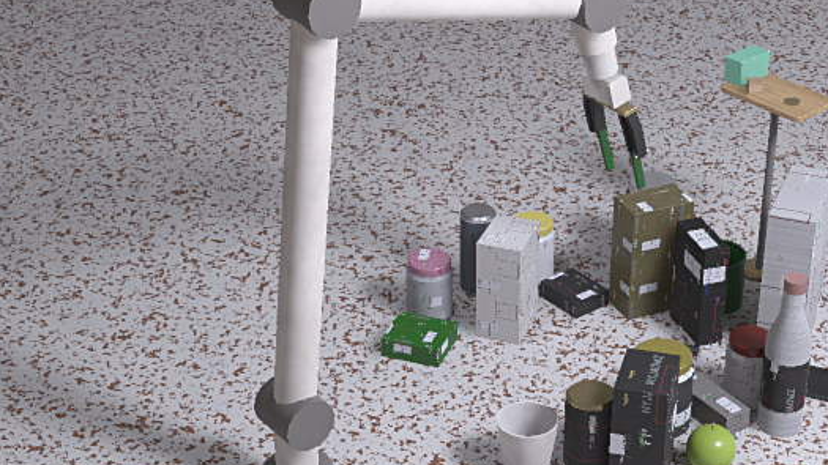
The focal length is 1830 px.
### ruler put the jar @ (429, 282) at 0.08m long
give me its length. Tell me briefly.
From what you told me, 0.08m.

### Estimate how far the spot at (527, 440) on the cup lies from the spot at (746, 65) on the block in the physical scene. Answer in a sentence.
I get 0.57m.

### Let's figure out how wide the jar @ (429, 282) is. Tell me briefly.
0.05m

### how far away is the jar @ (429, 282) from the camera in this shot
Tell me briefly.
2.14m.

